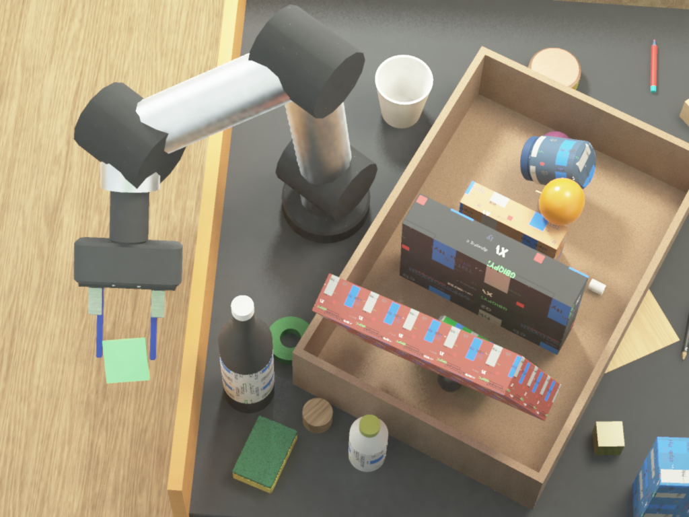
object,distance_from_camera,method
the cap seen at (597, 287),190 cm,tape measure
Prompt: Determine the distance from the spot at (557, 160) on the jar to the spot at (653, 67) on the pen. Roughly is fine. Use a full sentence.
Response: The vector from the spot at (557, 160) on the jar to the spot at (653, 67) on the pen has a length of 23 cm.

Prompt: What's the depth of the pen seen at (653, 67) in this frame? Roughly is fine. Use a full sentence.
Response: The scene depth at the pen seen at (653, 67) is 204 cm.

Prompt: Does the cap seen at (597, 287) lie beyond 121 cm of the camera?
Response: Yes.

